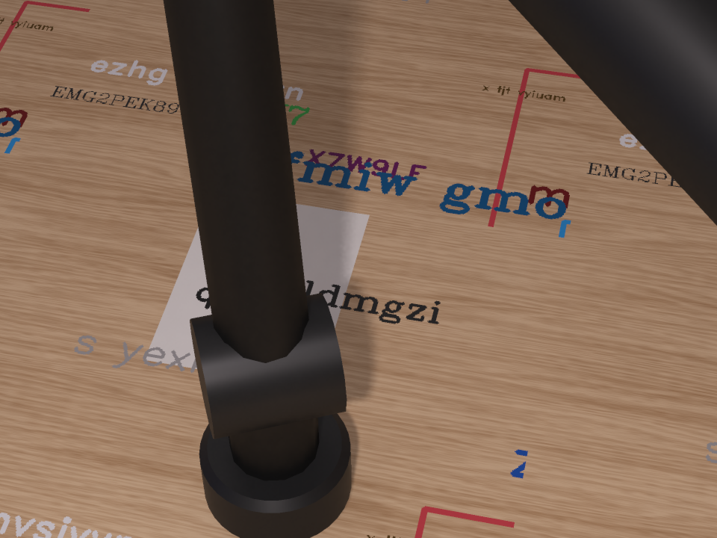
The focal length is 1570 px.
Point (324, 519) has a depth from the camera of 73 cm.
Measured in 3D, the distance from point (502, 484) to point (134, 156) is 30.5 cm.
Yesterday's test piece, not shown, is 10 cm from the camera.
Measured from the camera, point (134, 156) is 91.4 cm away.
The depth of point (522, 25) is 98.9 cm.
